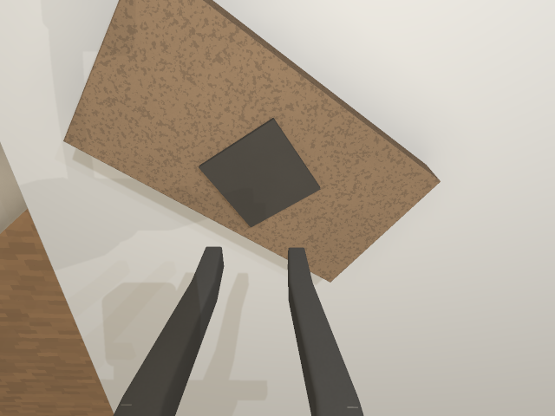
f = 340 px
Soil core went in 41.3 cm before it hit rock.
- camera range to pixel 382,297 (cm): 30.4
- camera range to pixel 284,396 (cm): 39.1
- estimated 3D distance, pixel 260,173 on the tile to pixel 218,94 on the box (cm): 5
